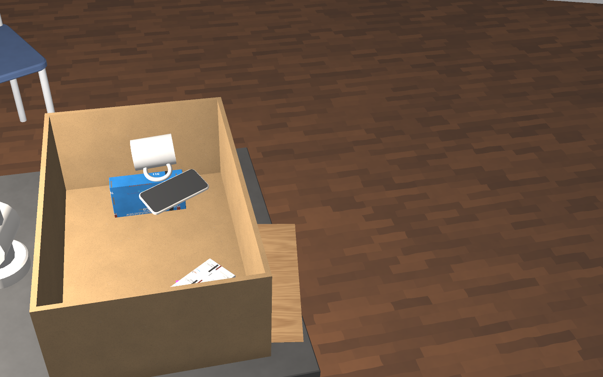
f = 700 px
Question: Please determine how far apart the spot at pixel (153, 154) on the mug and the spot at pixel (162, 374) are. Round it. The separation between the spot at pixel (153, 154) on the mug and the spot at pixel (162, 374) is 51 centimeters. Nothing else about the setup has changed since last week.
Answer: 51 centimeters.

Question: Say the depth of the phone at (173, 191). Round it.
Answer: 157 centimeters.

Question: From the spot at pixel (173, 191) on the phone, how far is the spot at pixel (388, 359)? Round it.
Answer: 97 centimeters.

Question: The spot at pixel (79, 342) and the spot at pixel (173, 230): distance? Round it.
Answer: 45 centimeters.

